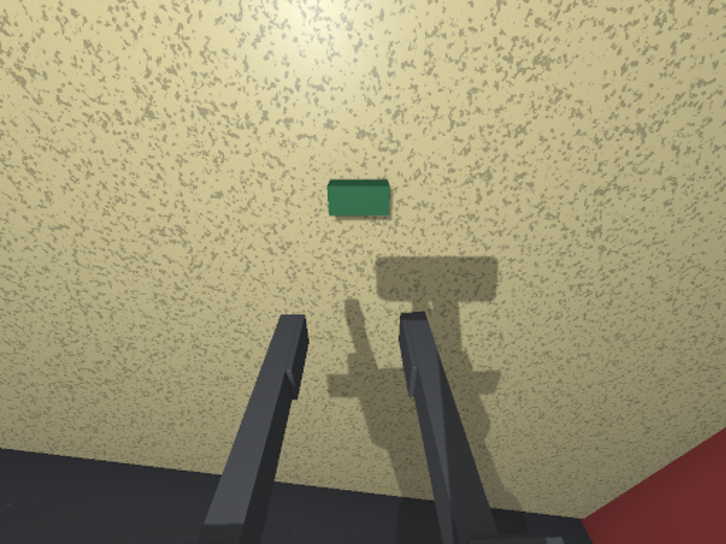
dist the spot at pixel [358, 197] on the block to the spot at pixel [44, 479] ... 60.8 cm
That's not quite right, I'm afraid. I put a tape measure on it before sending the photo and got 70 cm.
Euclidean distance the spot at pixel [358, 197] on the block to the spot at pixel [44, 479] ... 70 cm
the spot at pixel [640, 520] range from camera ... 54.7 cm
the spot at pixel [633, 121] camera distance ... 24.1 cm
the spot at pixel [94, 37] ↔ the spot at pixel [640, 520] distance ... 105.1 cm
